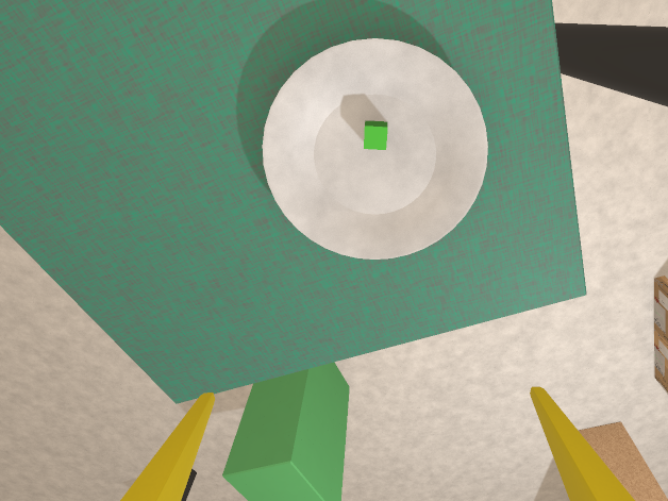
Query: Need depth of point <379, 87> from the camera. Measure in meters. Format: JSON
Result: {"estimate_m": 0.337}
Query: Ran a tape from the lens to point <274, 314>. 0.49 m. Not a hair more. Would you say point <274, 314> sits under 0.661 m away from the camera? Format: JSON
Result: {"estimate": true}
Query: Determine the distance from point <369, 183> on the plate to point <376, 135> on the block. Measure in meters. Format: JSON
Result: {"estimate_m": 0.057}
